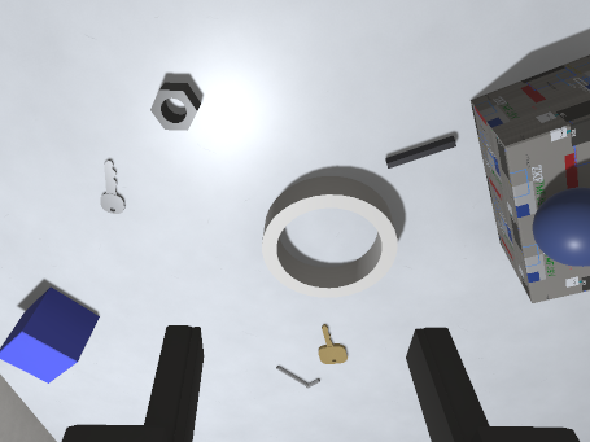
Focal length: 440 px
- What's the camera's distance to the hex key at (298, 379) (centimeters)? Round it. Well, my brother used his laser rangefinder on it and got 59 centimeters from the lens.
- Depth: 59 centimeters.
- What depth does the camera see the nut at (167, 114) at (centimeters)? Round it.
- The camera is 36 centimeters from the nut at (167, 114).
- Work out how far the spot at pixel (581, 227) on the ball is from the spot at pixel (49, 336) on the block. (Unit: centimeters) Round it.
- I get 50 centimeters.
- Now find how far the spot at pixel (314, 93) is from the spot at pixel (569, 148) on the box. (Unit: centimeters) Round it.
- It comes to 18 centimeters.
